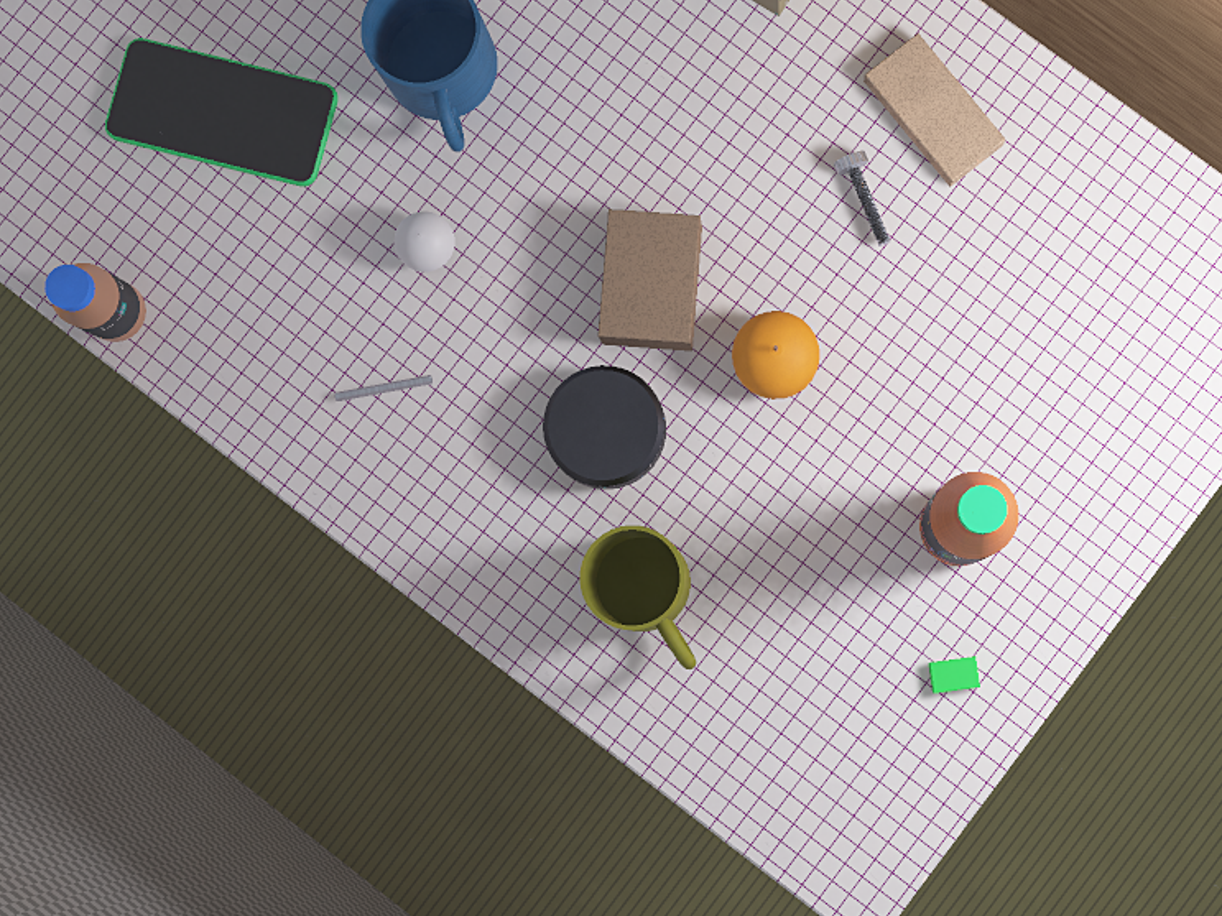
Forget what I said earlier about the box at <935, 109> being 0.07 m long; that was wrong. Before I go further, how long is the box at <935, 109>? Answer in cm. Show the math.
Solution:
Depth ≈ 150.7 cm
Edge pixels: (890, 56), (978, 164)
Span in the image = sqrt((978 - 890)^2 + (164 - 56)^2) = 139 px
Focal length ≈ 2130 px
Physical span = depth * span in the image / focal length = 150.7 * 139 / 2130 = 9.8 cm
